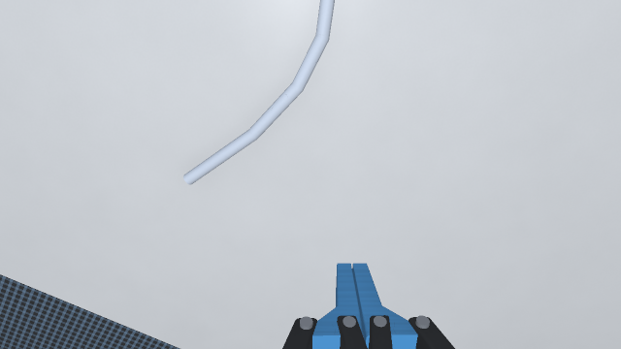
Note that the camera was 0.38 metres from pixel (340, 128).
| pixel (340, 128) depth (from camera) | 0.38 metres |
